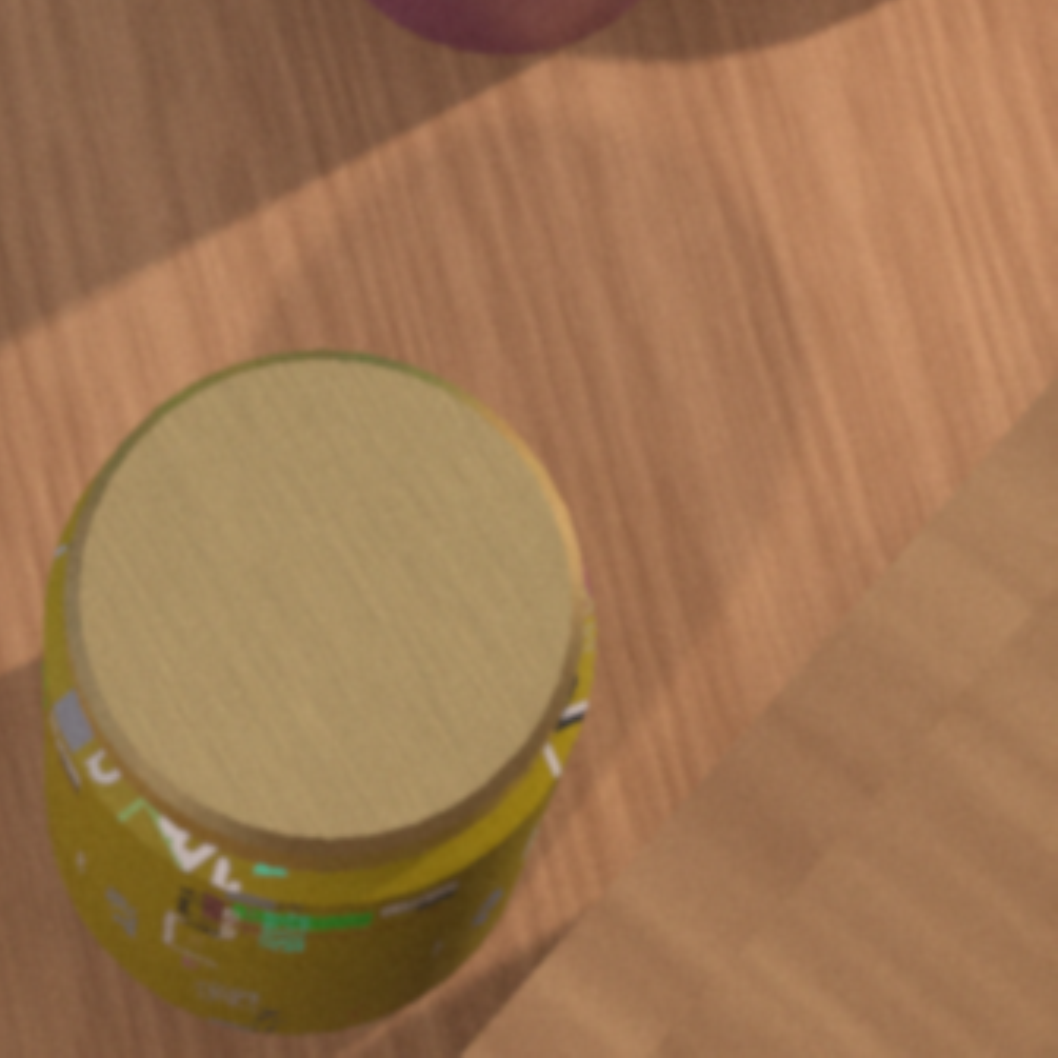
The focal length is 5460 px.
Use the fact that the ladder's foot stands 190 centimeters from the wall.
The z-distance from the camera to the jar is 70.9 centimeters.
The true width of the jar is 7.2 centimeters.
